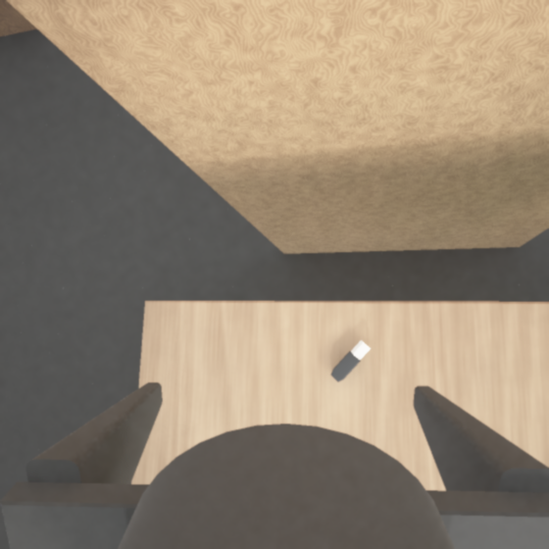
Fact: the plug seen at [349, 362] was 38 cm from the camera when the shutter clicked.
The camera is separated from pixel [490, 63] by 35.8 cm.
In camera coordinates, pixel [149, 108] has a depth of 44.3 cm.
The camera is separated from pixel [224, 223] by 126.3 cm.
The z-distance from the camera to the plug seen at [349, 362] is 38 cm.
